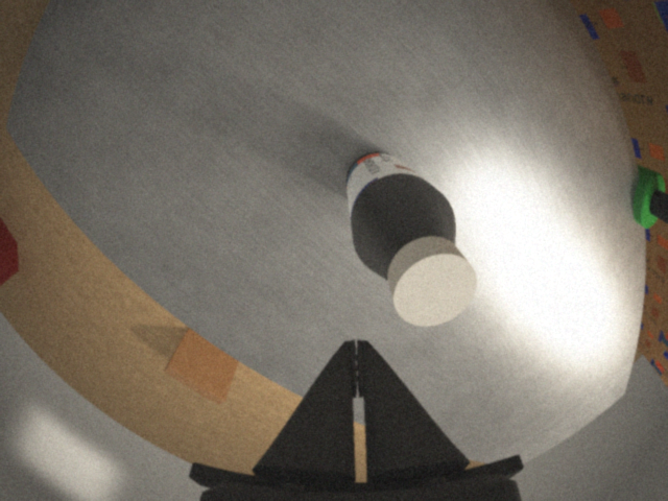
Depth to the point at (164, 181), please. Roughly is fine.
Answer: 9 inches.
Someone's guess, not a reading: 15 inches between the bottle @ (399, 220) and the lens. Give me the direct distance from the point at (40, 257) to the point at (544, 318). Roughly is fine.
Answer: 104 inches.
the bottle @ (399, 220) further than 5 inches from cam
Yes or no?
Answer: No.
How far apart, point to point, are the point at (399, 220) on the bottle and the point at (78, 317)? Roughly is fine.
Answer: 97 inches.
